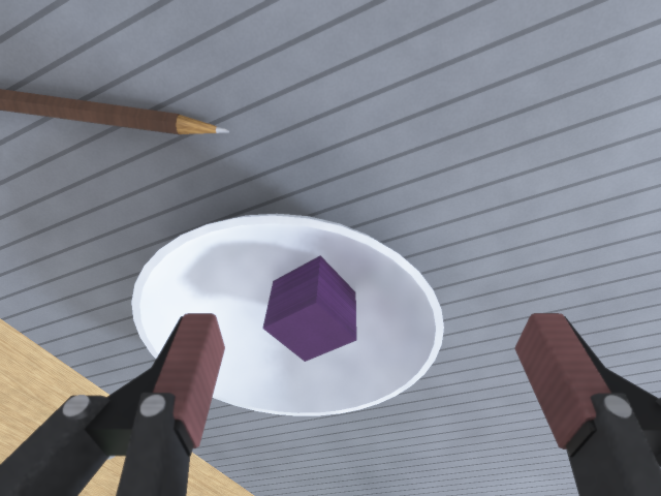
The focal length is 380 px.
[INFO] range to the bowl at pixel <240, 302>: 18 cm
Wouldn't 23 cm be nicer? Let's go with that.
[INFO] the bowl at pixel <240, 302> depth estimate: 18 cm
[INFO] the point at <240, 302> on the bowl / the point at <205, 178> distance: 6 cm
